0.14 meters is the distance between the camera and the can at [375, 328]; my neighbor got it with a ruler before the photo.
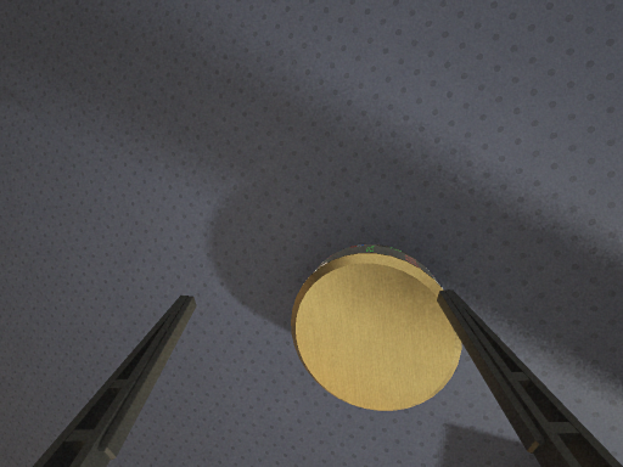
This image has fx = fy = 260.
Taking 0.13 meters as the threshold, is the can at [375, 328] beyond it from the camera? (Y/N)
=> Y
